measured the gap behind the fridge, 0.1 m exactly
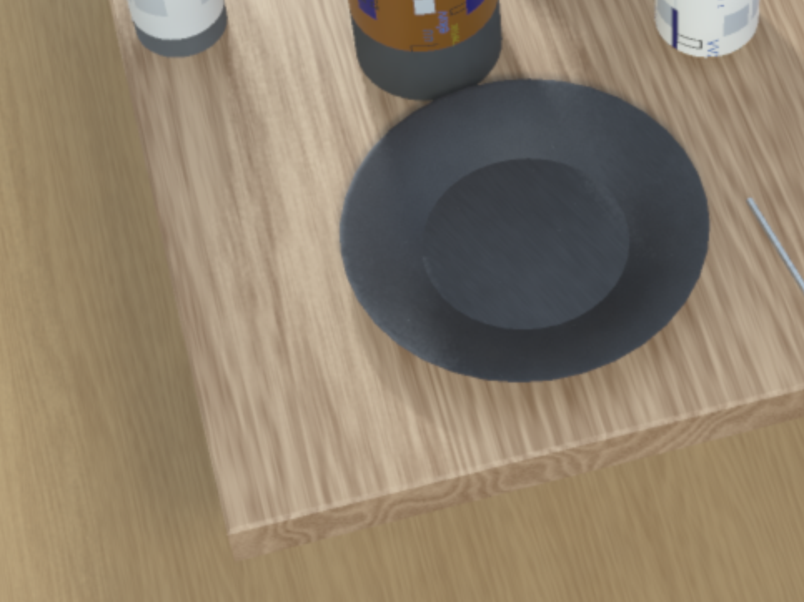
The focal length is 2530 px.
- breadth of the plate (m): 0.2
